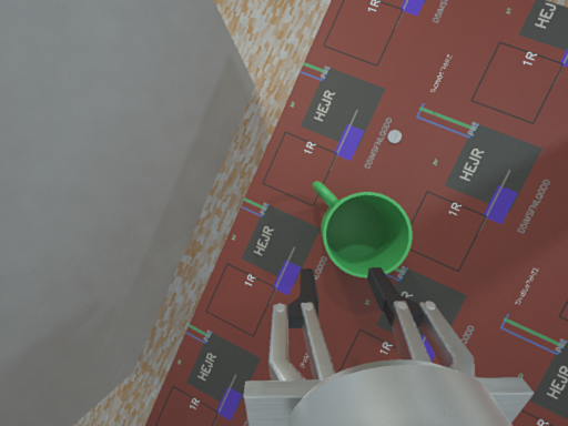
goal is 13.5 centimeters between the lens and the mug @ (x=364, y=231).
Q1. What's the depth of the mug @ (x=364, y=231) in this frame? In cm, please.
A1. around 34.5 centimeters

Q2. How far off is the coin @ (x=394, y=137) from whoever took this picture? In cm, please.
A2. around 34.1 centimeters

